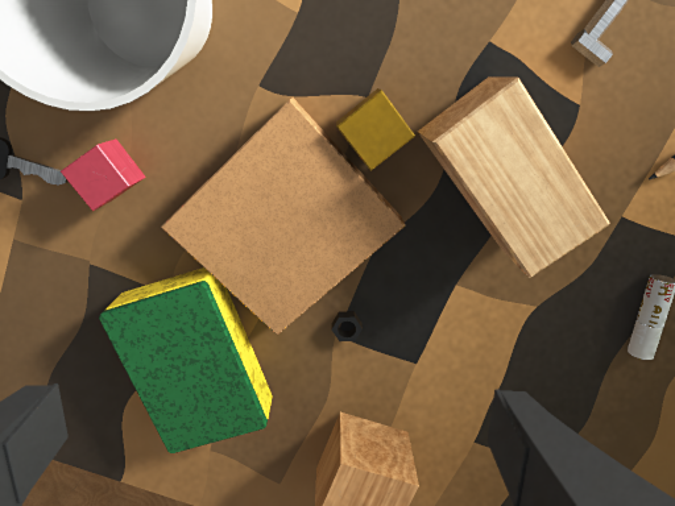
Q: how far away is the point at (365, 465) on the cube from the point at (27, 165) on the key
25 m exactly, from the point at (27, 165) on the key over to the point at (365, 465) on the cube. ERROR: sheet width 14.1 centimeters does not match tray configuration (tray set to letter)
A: Roughly 25.2 centimeters. The 25 m figure must have the wrong number or unit.
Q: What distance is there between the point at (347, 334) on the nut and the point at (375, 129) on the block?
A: ~12.7 centimeters
